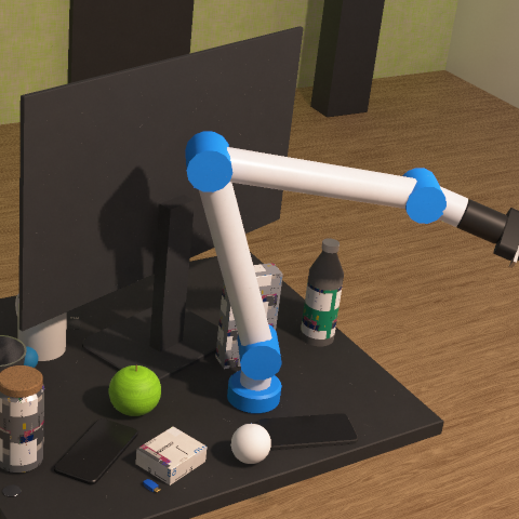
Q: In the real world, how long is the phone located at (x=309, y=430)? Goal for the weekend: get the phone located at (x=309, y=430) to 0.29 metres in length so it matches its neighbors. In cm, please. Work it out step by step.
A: Distance ≈ 183.5 cm
Opposite edges: (269, 434), (353, 428)
Span in the image = √((353 − 269)² + (434 − 428)²) = 84 px
Focal length ≈ 1160 px
True span = distance × span in the image / focal length = 183.5 × 84 / 1160 = 13.3 cm
